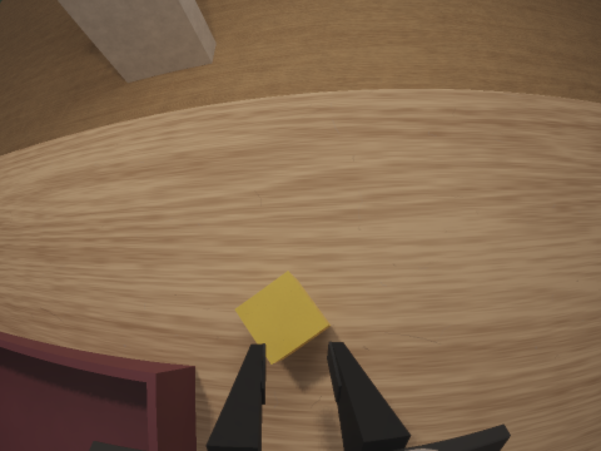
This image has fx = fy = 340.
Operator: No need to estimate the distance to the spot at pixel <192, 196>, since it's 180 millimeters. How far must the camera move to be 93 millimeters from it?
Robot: That comes to 87 millimeters.
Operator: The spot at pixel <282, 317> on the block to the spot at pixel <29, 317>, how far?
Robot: 187 millimeters
